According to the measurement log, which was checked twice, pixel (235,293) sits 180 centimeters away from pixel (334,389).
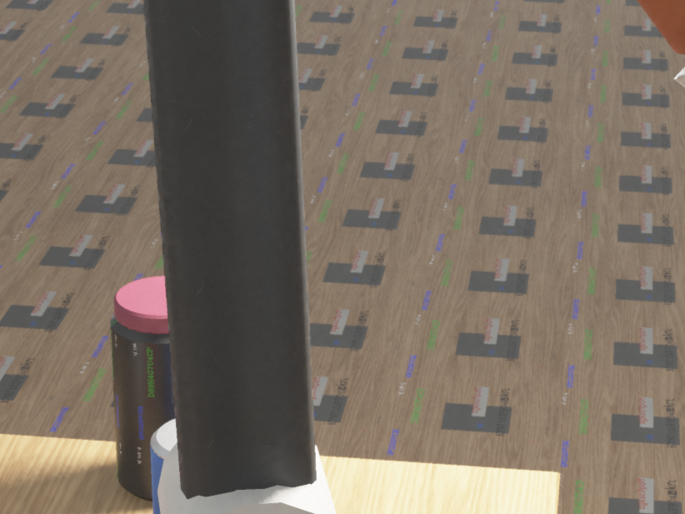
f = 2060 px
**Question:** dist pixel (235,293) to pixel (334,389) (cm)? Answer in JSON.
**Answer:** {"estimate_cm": 180}

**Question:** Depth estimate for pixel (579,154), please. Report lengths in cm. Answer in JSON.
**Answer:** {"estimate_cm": 356.4}

